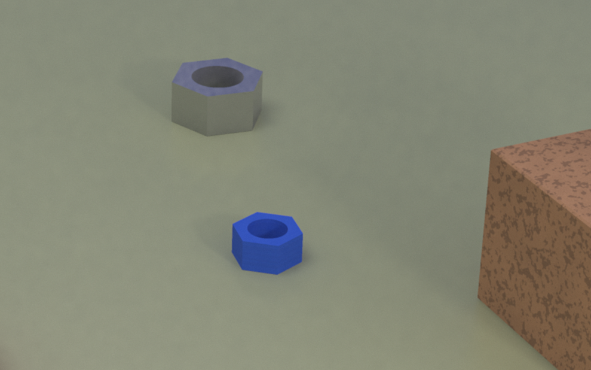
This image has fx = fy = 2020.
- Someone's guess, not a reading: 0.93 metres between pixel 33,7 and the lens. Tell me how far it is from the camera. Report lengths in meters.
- about 1.054 metres
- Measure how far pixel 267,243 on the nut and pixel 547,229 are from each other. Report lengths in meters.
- about 0.123 metres
